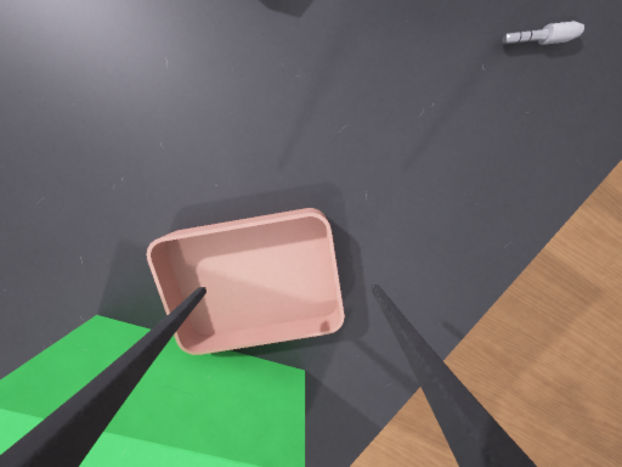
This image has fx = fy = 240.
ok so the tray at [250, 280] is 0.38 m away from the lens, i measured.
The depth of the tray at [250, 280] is 0.38 m.
